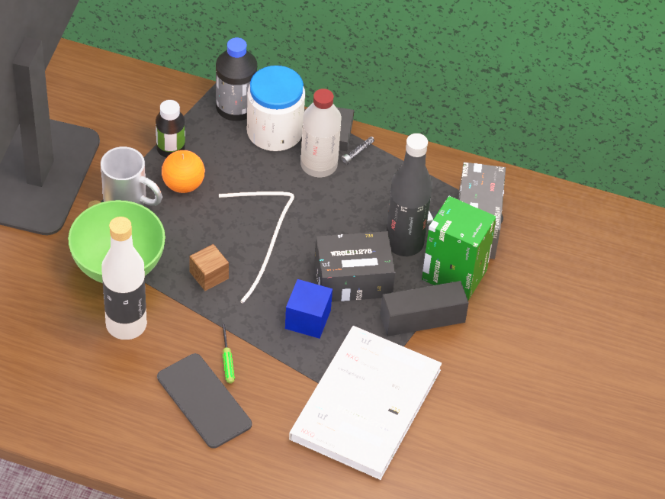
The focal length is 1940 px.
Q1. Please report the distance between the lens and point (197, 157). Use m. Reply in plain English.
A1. It's about 2.97m away.

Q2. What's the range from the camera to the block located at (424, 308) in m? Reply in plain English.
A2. Depth: 2.82m.

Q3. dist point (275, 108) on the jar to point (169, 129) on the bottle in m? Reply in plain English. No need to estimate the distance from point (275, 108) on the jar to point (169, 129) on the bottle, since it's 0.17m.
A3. You said it's 0.17m.

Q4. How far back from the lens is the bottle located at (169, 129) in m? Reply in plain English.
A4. That's 3.03m.

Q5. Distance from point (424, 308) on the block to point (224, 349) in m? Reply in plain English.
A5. Straight line: 0.3m.

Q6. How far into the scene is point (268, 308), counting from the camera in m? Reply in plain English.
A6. 2.91m from the camera.

